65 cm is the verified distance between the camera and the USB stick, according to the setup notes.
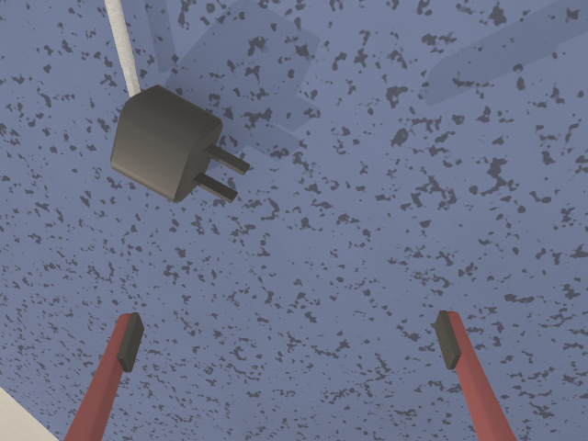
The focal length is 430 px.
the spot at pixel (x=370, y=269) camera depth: 17 cm
